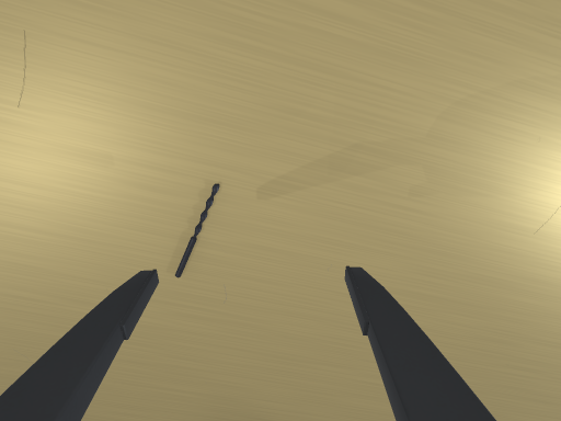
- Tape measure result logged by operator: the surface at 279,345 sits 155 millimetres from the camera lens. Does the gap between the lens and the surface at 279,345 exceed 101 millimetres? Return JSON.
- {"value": true}
